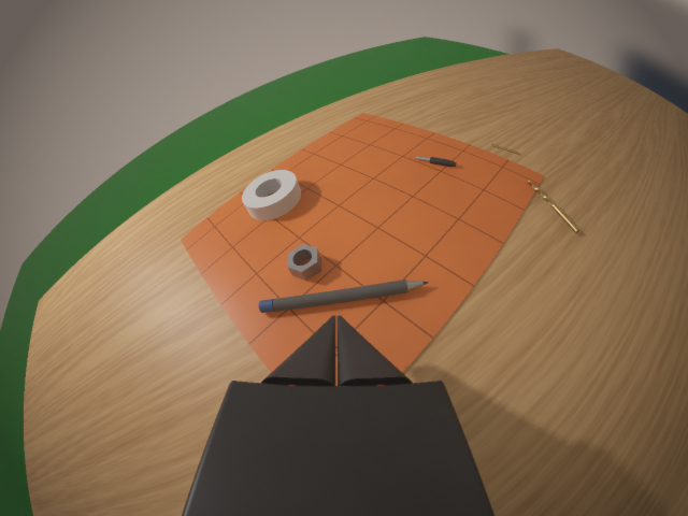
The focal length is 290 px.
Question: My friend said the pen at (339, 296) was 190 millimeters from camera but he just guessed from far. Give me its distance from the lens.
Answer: 210 millimeters.

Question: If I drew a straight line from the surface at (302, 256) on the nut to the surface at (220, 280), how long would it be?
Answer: 86 millimeters.

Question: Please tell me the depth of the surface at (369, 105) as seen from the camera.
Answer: 433 millimeters.

